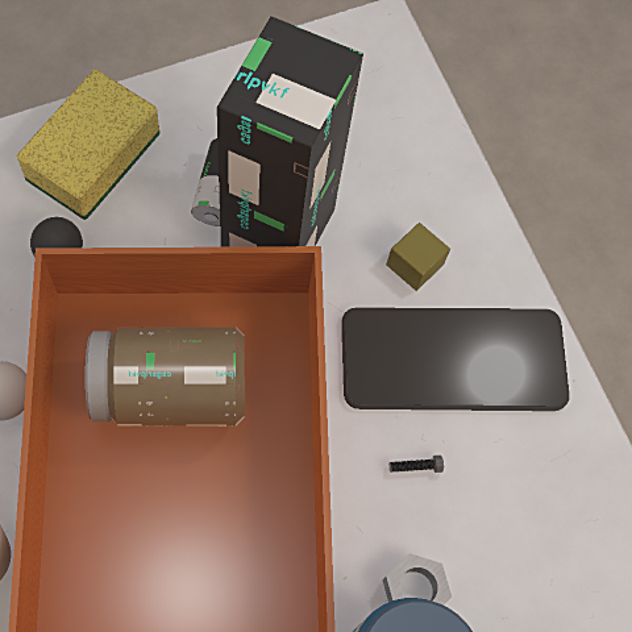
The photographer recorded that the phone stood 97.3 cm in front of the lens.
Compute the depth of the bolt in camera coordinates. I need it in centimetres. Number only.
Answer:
93.8
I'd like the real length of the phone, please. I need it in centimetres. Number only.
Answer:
19.8
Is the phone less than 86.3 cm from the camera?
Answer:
no
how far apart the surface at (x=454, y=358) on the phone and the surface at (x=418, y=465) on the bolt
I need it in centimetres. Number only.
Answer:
10.6
